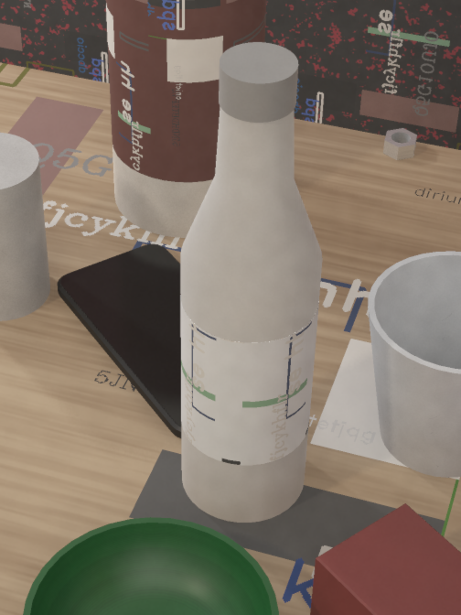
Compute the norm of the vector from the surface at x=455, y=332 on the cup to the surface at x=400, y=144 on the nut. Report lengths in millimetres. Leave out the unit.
211

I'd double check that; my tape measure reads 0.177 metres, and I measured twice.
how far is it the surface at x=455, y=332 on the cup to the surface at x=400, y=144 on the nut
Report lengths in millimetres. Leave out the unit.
177

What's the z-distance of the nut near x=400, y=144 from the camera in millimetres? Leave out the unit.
740

